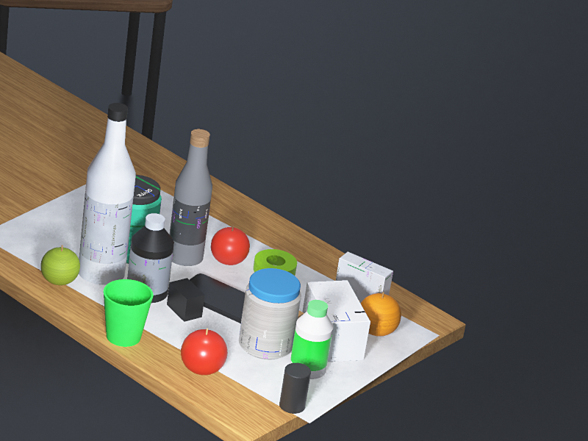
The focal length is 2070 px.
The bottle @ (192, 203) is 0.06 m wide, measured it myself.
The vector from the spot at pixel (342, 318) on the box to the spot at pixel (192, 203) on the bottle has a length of 0.34 m.
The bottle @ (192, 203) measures 0.06 m across.
